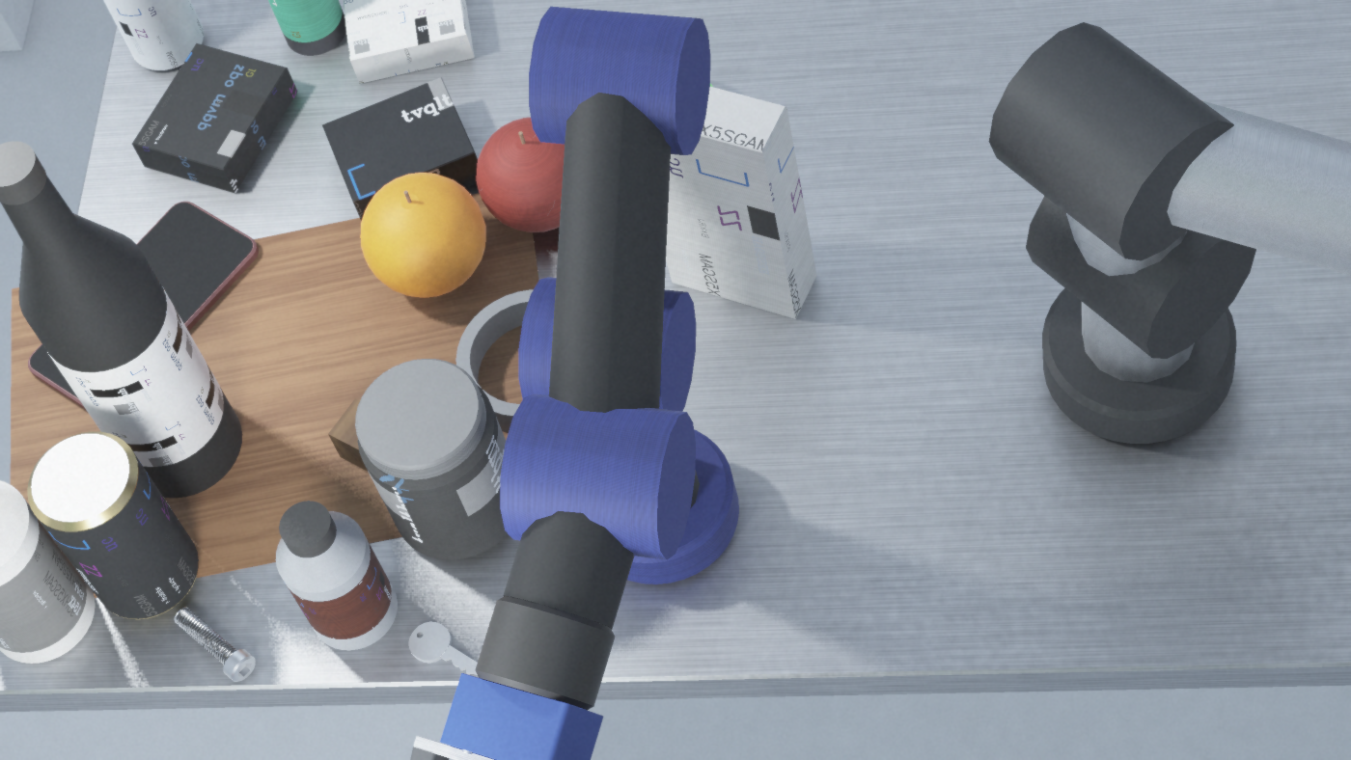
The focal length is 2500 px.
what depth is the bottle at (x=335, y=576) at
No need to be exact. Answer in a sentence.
Relative to the camera, the bottle at (x=335, y=576) sits at a depth of 142 cm.
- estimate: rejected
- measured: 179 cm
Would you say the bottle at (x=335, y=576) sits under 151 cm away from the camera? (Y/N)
N
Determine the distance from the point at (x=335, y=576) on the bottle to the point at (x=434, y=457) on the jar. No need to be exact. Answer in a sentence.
The distance from the point at (x=335, y=576) on the bottle to the point at (x=434, y=457) on the jar is 11 cm.
